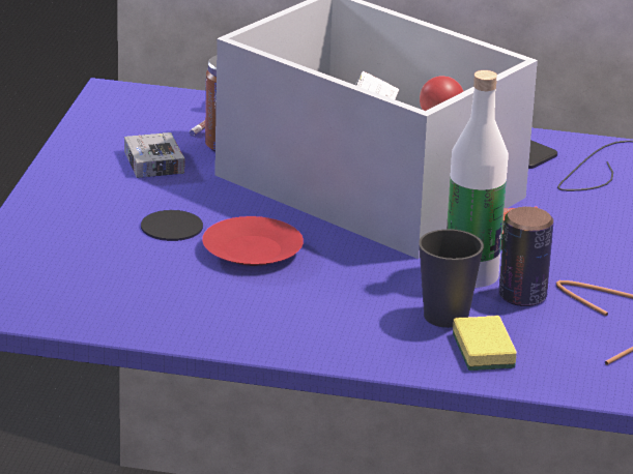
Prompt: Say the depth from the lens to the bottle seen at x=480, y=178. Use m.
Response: 3.2 metres

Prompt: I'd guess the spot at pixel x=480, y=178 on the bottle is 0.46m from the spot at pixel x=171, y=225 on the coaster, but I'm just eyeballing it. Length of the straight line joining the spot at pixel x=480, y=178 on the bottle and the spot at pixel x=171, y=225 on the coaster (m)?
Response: 0.47 metres

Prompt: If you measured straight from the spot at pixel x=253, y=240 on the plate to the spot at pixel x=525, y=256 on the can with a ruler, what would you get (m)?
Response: 0.41 metres

